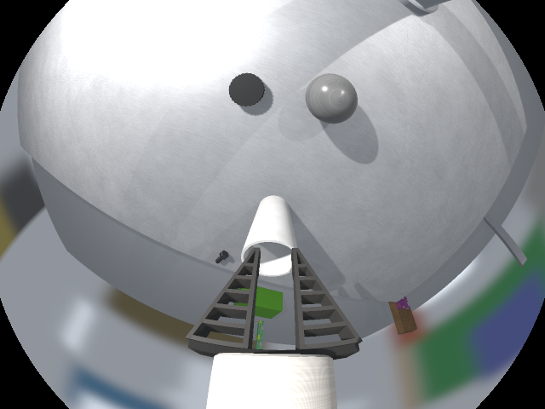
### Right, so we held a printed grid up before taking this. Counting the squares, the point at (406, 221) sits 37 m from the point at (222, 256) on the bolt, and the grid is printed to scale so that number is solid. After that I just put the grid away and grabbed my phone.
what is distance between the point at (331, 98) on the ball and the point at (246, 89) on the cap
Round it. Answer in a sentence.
My estimate is 10 centimetres.

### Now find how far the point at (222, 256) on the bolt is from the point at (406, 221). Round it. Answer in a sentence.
Roughly 37 centimetres. The 37 m figure must have the wrong number or unit.

